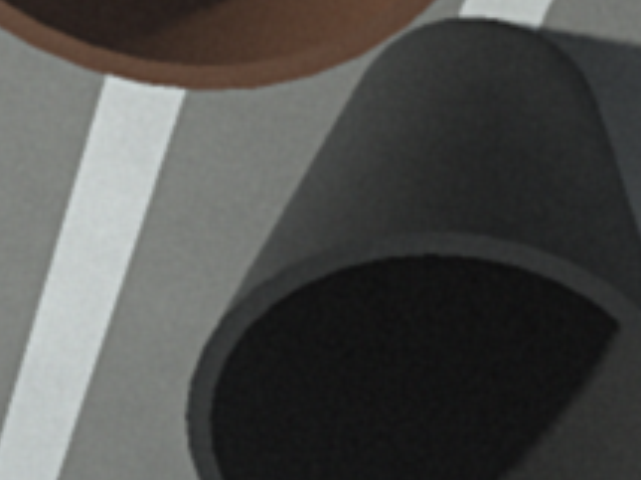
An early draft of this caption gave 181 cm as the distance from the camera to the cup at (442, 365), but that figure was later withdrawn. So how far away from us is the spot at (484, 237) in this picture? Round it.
Around 15 cm

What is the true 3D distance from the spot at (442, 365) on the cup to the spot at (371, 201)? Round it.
Around 7 cm

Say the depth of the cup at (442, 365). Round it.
Around 22 cm

